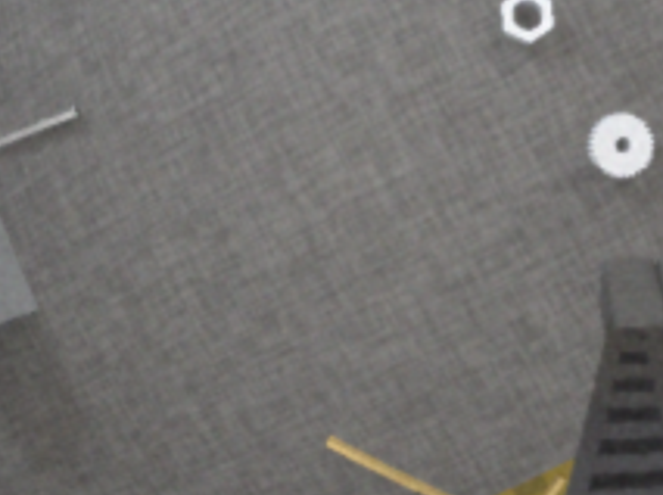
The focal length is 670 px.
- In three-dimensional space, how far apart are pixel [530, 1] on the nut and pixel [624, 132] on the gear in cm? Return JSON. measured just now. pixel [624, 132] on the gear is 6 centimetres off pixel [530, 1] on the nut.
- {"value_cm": 6}
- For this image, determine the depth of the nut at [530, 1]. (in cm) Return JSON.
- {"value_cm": 22.5}
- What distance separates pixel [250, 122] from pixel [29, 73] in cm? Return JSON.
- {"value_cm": 11.3}
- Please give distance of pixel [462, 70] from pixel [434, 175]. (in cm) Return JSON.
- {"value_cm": 4.1}
